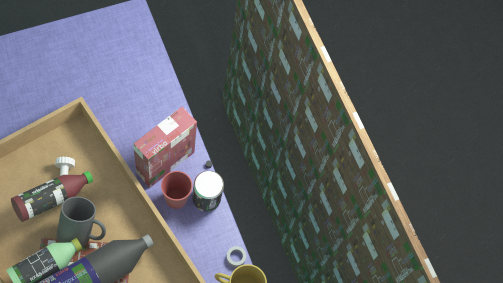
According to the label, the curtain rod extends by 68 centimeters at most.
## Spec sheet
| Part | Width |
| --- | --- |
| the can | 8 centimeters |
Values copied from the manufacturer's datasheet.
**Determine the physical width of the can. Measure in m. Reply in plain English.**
0.08 m, as you mentioned.

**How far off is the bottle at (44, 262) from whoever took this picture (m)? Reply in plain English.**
1.91 m.

